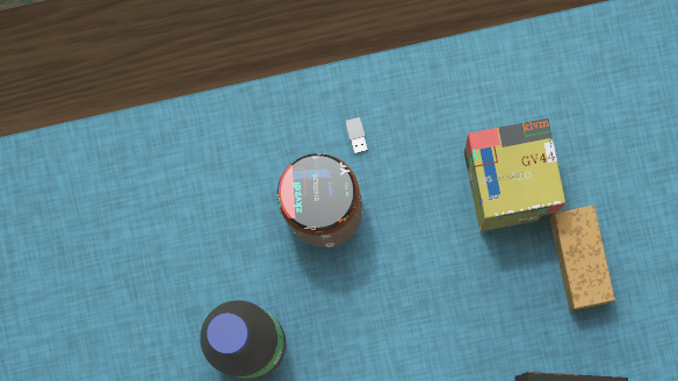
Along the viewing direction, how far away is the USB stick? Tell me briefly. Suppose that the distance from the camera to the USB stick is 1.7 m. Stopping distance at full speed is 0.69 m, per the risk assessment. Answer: The distance from the camera to the USB stick is 1.7 m.
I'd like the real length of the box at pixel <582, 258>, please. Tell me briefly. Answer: The true length of the box at pixel <582, 258>, not its pixel size, is 0.08 m.
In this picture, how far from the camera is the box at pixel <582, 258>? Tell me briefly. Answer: In camera coordinates, the box at pixel <582, 258> has a depth of 1.65 m.
